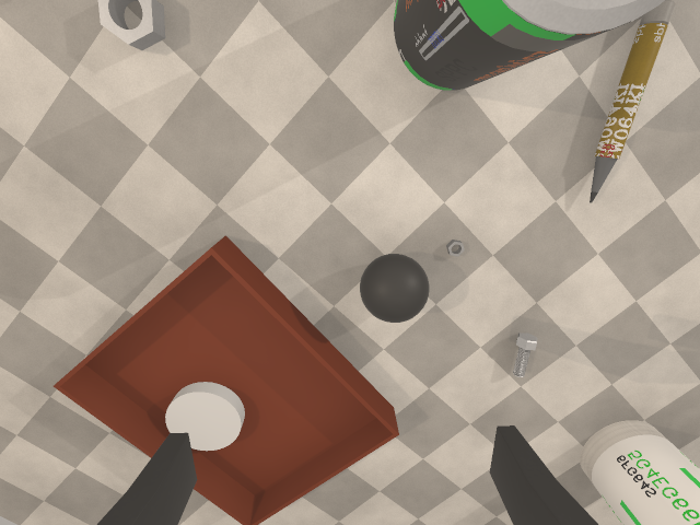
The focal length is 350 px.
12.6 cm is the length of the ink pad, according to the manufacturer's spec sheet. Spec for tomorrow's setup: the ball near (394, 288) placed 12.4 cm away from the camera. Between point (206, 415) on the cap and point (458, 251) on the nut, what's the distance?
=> 21.4 cm.
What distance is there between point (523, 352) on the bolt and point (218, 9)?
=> 28.5 cm.
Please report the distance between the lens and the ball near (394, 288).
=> 19.8 cm.
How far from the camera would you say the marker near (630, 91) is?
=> 19.4 cm.
